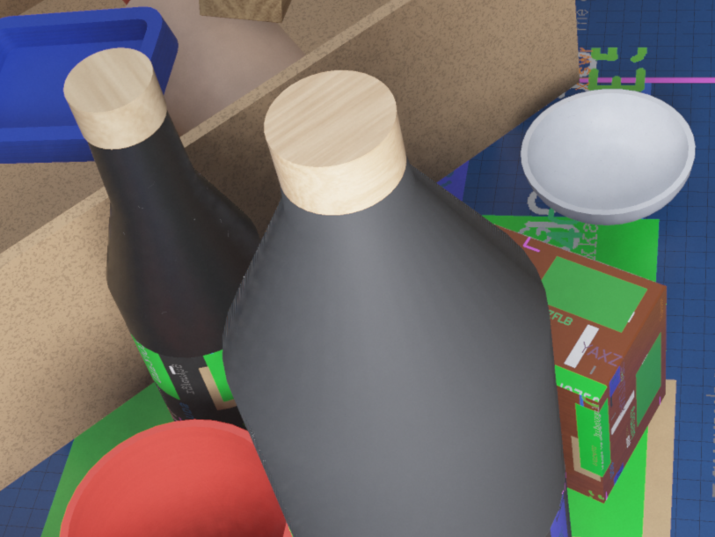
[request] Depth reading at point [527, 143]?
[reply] 68.2 centimeters from the camera.
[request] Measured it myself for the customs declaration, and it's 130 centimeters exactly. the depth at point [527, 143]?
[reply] That's given as 130 centimeters.
